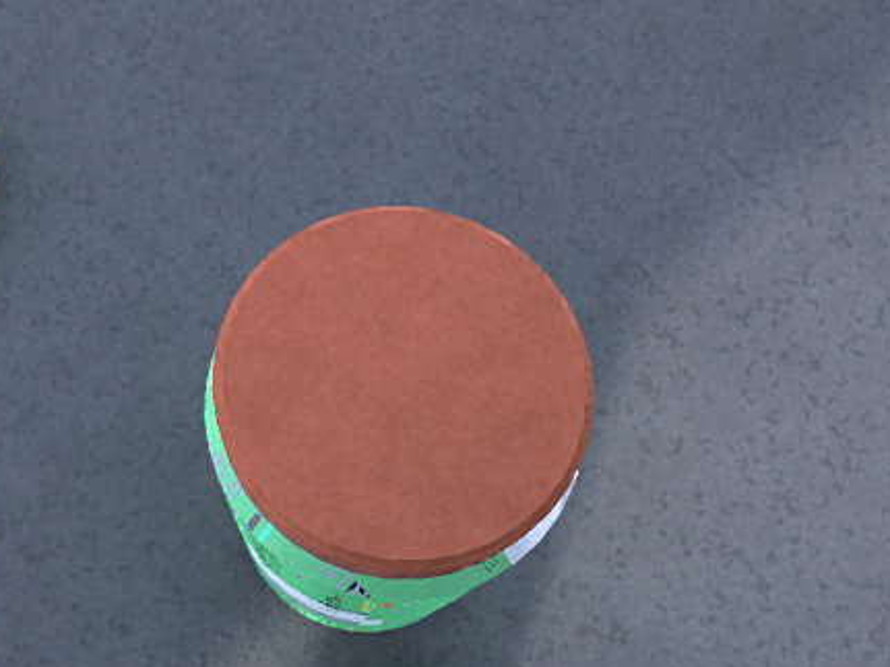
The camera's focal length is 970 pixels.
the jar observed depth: 17.6 cm.
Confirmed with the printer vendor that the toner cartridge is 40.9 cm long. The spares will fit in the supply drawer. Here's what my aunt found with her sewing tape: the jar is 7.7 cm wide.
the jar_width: 7.7 cm.
